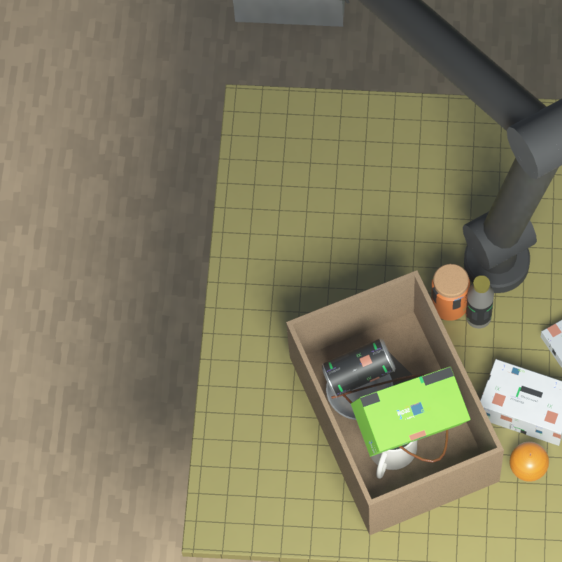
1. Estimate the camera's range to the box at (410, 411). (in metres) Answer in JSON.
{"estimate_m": 4.12}
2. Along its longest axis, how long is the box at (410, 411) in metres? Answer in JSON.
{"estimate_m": 0.19}
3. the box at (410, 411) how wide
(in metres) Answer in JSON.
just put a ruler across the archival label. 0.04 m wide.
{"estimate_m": 0.1}
